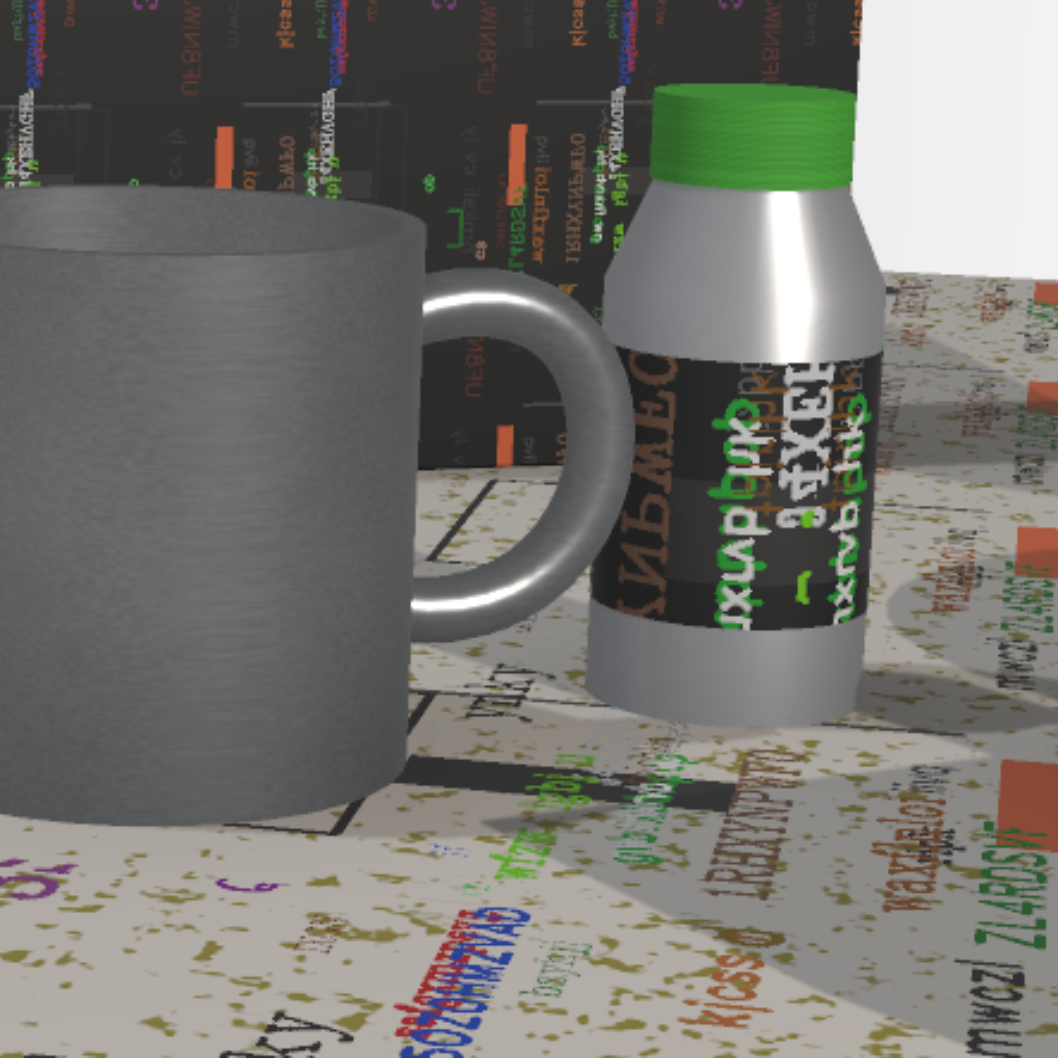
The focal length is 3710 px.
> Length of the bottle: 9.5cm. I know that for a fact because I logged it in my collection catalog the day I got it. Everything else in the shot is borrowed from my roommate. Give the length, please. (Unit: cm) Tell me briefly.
The true length of the bottle, not its pixel size, is 9.5cm.
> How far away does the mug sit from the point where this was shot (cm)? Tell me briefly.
The depth of the mug is 48.9cm.
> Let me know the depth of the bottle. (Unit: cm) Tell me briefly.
The bottle is at a depth of 54.5cm.
